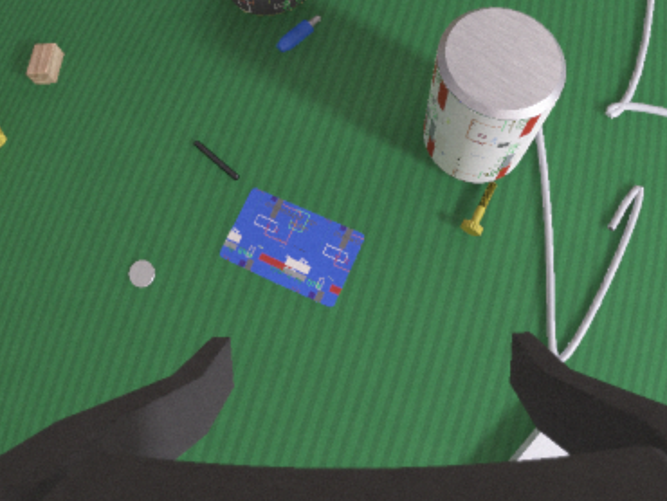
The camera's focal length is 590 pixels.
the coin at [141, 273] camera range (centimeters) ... 39.5
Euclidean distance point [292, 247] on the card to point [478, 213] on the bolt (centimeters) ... 12.6
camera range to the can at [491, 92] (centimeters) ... 29.2
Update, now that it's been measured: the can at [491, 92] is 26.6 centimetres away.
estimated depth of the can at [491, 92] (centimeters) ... 26.6
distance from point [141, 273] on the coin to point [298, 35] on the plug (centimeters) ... 19.1
